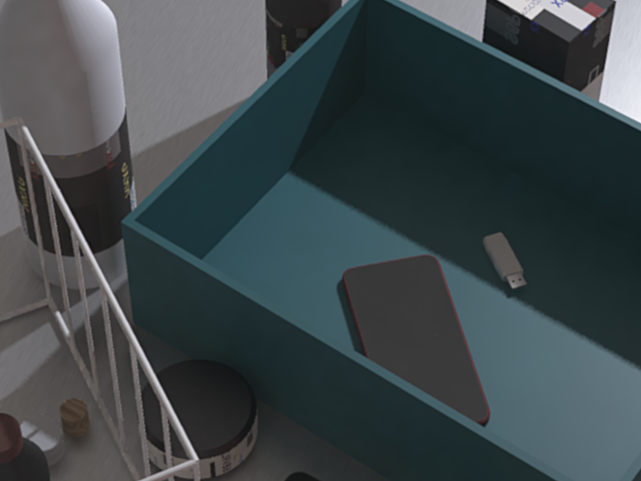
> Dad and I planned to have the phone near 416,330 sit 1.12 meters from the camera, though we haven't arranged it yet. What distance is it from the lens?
Around 1.45 meters.
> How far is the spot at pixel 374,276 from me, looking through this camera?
Around 1.48 meters.
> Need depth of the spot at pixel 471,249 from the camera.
Around 1.51 meters.
